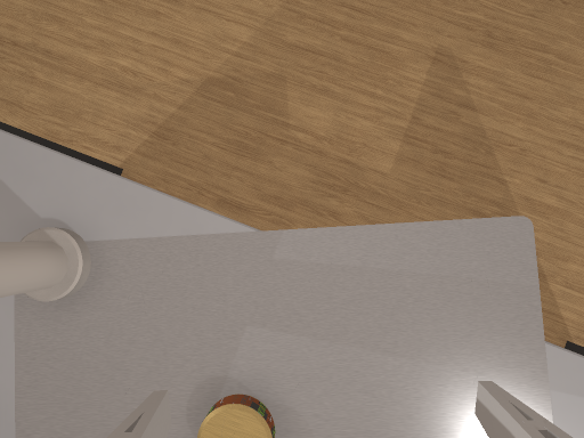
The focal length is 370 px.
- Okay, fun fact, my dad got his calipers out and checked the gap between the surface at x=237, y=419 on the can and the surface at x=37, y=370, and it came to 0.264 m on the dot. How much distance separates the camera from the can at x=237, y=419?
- 0.408 m
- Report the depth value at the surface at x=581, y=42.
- 1.124 m
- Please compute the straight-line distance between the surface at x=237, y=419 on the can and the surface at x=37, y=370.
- 0.264 m
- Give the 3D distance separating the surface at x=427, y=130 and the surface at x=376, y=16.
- 0.396 m
